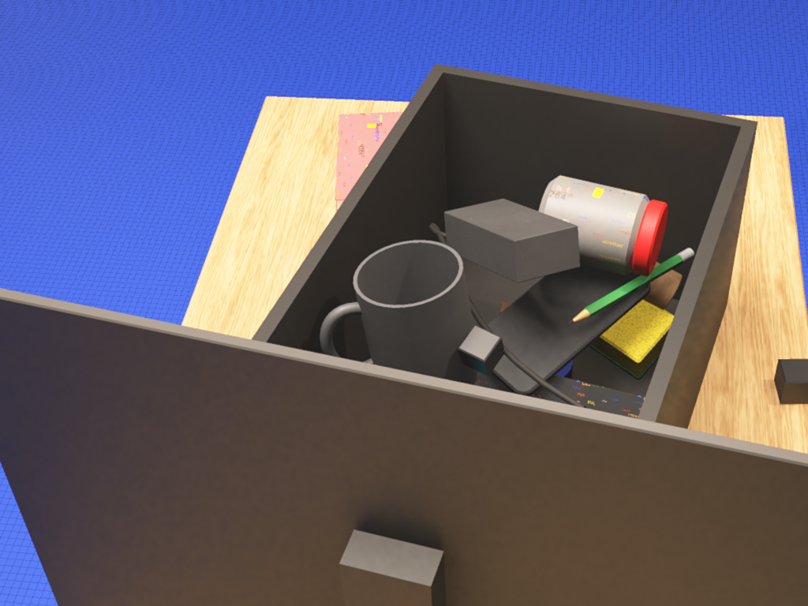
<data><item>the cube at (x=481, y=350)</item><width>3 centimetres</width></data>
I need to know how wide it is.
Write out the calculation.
True size = 3.0 cm (your figure)
No estimate is needed, so the answer is 3.0 cm.
